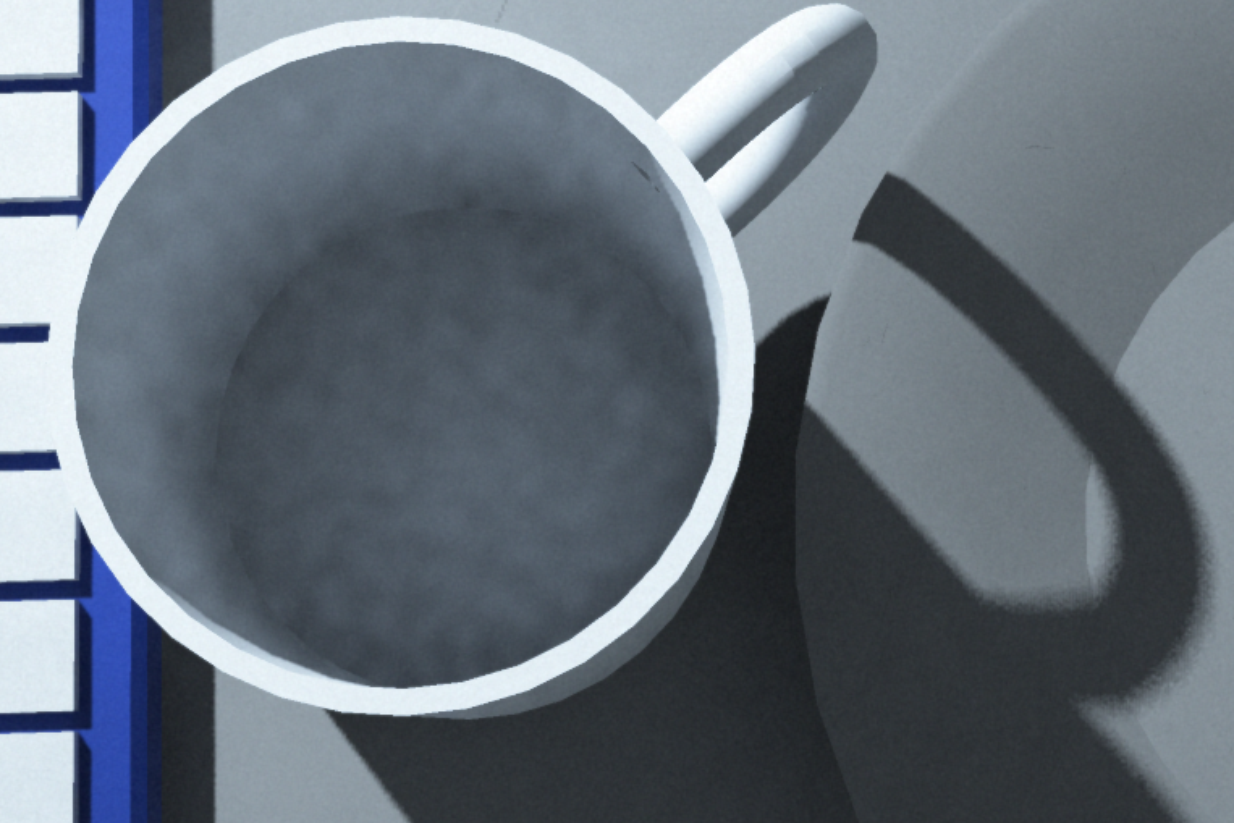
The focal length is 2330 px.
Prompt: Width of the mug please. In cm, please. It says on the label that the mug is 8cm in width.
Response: 8cm.

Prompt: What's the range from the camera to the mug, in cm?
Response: 35.7cm.

